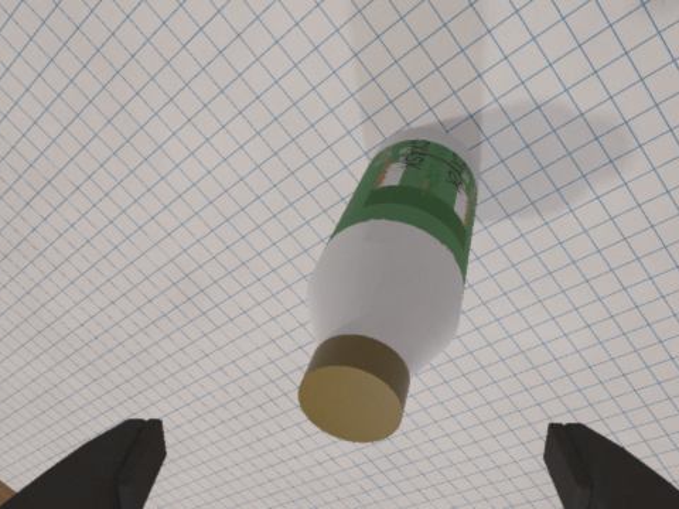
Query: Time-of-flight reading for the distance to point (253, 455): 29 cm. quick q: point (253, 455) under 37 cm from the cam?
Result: Yes
